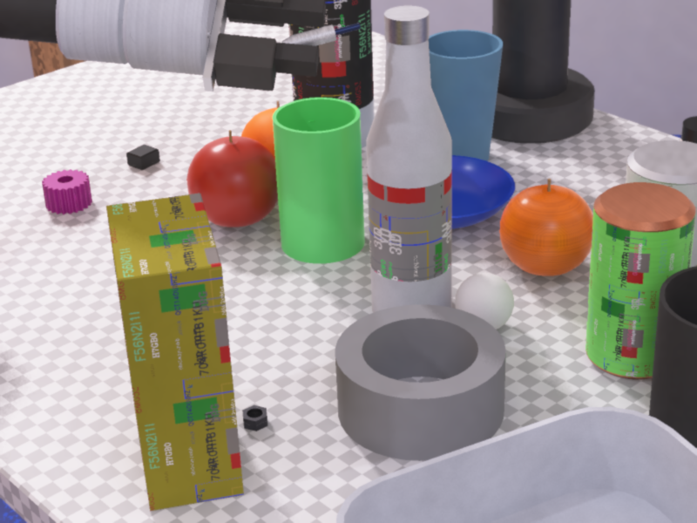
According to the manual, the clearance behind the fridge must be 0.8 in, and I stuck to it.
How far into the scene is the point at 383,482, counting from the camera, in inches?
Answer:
approx. 29.6 in
